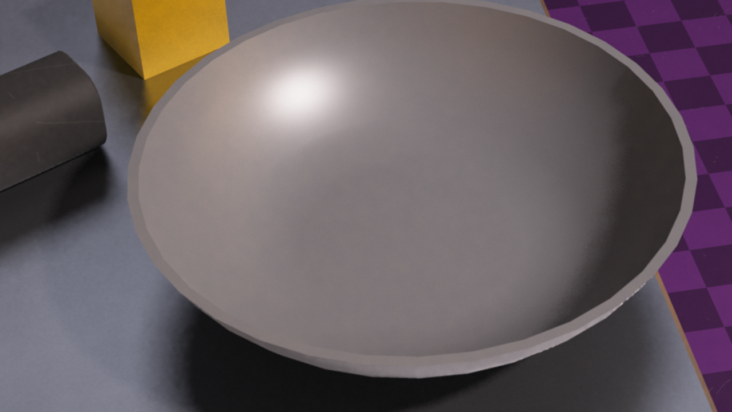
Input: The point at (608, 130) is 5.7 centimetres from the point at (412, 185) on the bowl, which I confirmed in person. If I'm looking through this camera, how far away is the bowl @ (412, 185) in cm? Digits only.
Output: 46.4
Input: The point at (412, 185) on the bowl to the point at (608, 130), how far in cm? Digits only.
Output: 5.7
